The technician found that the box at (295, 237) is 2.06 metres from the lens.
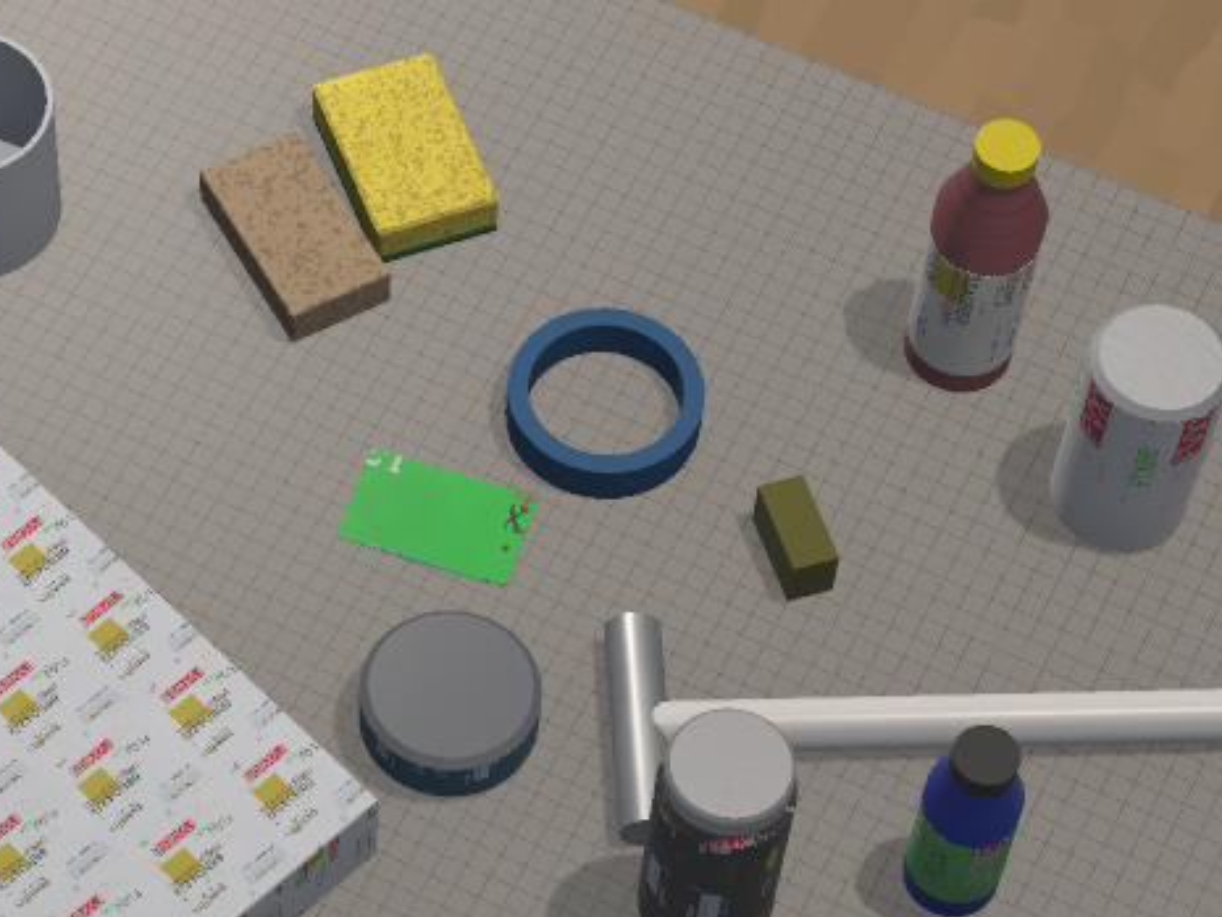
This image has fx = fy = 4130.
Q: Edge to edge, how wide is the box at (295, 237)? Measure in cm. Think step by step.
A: Distance from the camera = 206.0 cm (your figure)
Opposite edges: (244, 267), (342, 206)
Apparent span = sqrt((342 - 244)^2 + (267 - 206)^2) = 115 px
Physical span = distance from the camera * apparent span / focal length = 206.0 * 115 / 4130 = 5.7 cm
